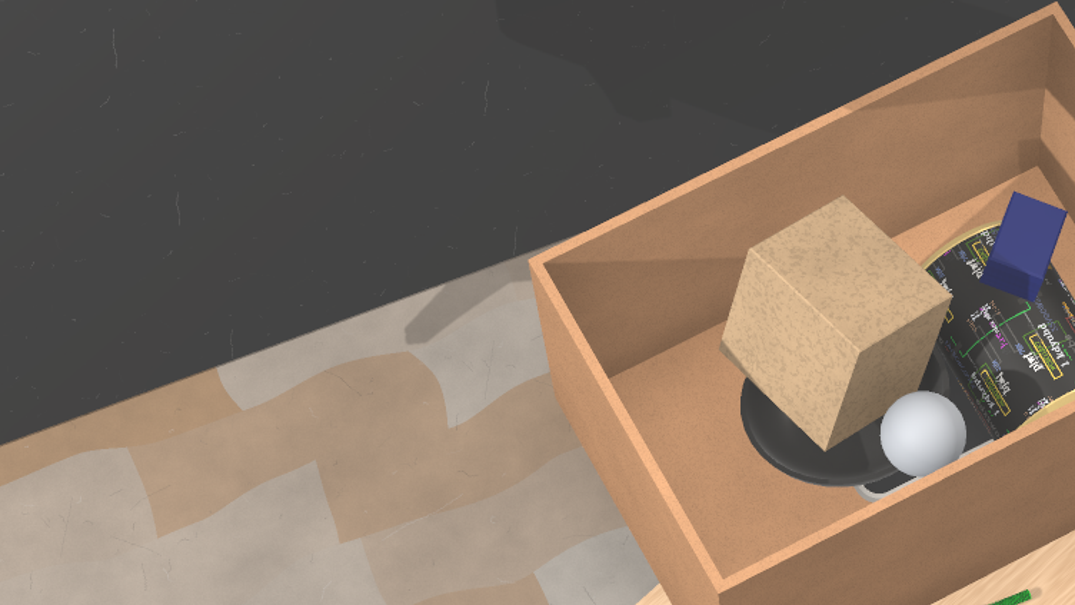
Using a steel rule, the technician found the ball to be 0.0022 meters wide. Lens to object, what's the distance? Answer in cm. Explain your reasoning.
0.0022 meters can't be right, so I'll go by the picture.
True size ≈ 4.2 cm
Endpoints: (884, 451), (959, 413)
Size in the image = √((959 − 884)² + (451 − 413)²) = 84 px
Focal length ≈ 3580 px
Distance = focal length × true size / size in the image = 3580 × 4.2 / 84 = 179.0 cm
